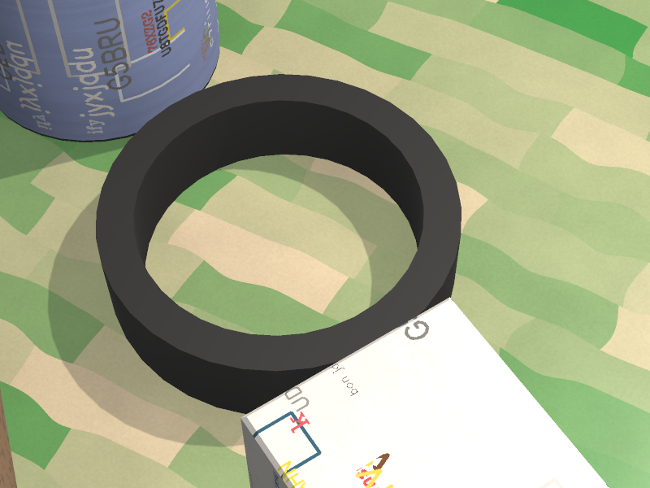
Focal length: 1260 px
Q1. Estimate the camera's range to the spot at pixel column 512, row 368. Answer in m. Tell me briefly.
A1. 0.329 metres from the camera.

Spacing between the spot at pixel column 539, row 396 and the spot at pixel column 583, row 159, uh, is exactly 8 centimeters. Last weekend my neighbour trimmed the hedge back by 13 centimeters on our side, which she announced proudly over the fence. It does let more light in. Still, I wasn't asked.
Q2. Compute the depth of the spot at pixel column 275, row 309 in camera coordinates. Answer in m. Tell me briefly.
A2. The depth is 0.337 metres.

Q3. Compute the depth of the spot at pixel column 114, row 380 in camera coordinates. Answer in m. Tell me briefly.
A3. That's 0.325 metres.

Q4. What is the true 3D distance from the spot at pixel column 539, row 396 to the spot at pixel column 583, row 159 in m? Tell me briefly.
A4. From what you told me, 0.08 metres.

